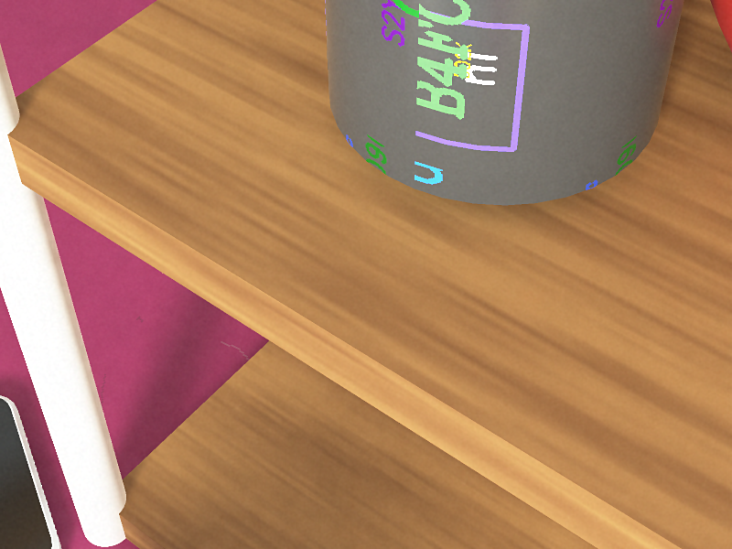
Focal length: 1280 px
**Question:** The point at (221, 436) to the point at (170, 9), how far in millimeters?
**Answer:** 163

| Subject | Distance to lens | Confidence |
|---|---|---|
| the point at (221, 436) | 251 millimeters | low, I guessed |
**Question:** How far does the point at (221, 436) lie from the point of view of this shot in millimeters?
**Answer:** 429

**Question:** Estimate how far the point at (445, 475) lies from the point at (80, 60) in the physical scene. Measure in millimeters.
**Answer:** 187

